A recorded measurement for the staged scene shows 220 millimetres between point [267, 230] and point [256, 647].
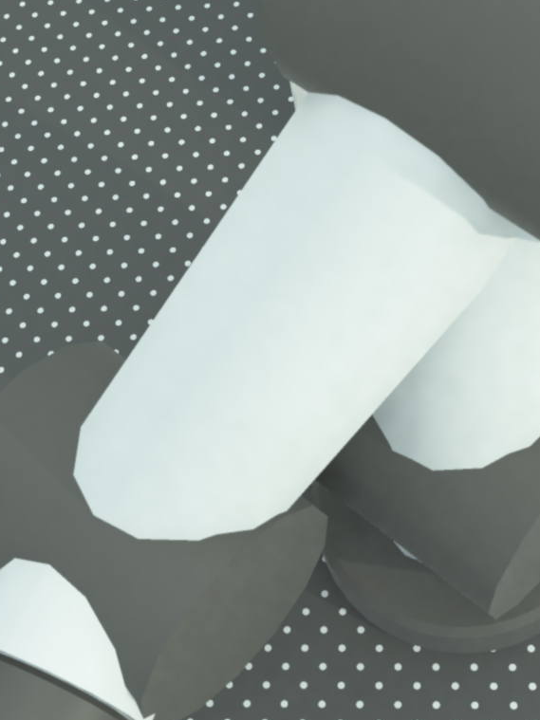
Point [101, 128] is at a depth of 817 millimetres.
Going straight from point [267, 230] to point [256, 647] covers 220 millimetres.
